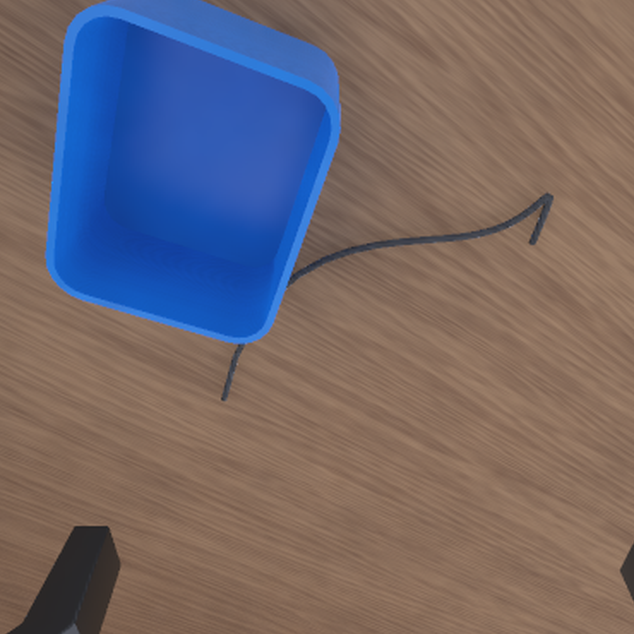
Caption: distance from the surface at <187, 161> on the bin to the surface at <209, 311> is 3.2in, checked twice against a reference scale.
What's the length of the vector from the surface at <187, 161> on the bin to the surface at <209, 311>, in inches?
3.2in
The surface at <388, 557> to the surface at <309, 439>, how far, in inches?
6in
